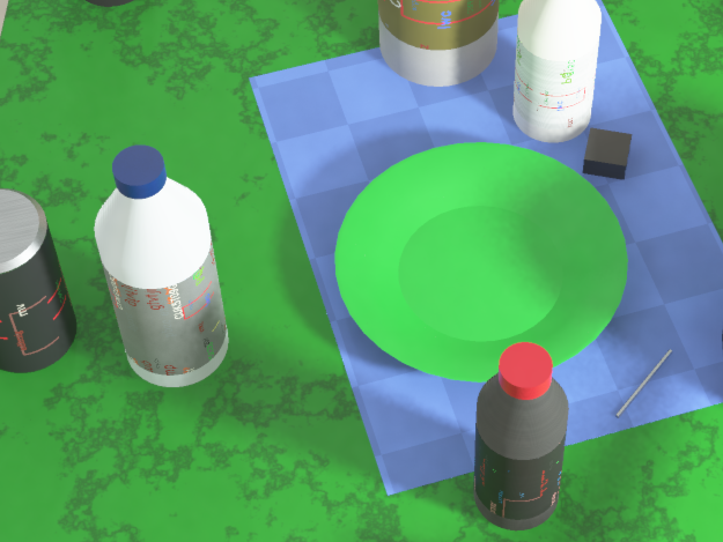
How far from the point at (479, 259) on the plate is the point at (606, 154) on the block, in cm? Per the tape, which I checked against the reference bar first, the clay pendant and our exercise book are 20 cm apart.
12 cm
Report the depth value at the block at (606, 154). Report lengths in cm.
126 cm
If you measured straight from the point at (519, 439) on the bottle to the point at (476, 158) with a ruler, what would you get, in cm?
29 cm
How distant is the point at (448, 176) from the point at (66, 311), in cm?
28 cm
